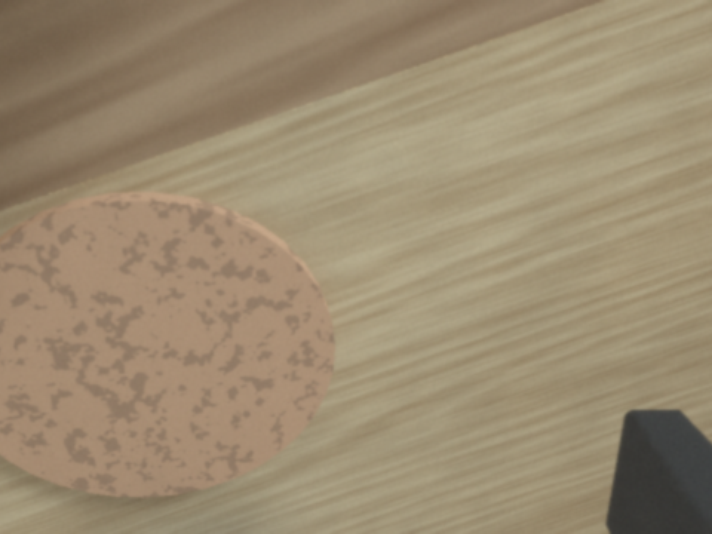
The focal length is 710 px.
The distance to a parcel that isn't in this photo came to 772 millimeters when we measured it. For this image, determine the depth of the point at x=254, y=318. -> approx. 160 millimeters
